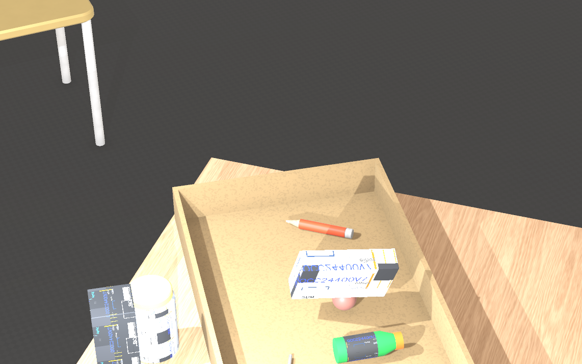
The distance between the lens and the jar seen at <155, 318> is 2.28 m.
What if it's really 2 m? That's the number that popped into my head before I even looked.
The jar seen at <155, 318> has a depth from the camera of 2.28 m.
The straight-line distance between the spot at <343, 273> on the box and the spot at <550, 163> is 1.91 m.
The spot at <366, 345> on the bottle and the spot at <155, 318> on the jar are 0.35 m apart.
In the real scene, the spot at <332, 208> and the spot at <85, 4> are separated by 1.56 m, point to point.
